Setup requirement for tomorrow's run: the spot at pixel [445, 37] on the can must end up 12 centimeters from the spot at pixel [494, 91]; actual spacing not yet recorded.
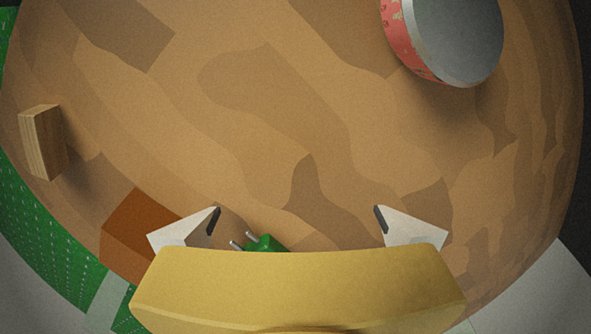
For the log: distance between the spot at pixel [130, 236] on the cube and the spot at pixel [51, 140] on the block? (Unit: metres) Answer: About 0.122 m.
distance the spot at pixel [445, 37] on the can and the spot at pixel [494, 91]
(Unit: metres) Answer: About 0.105 m.
